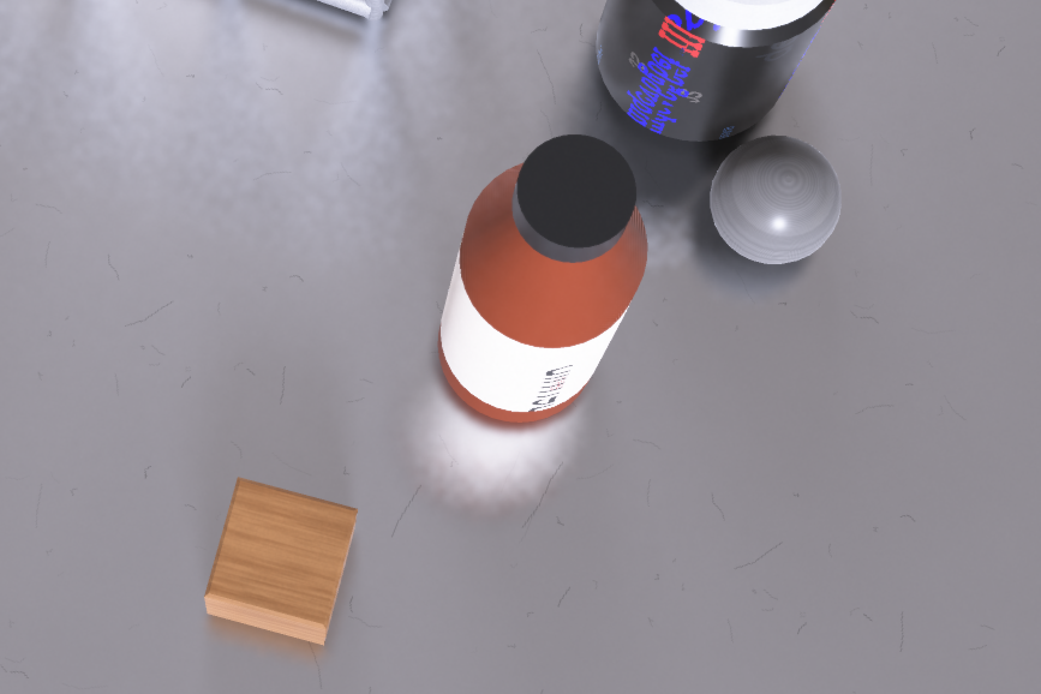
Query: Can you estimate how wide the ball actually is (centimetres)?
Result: 3.9 centimetres
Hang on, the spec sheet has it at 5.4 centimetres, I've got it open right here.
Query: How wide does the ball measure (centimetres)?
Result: 5.4 centimetres
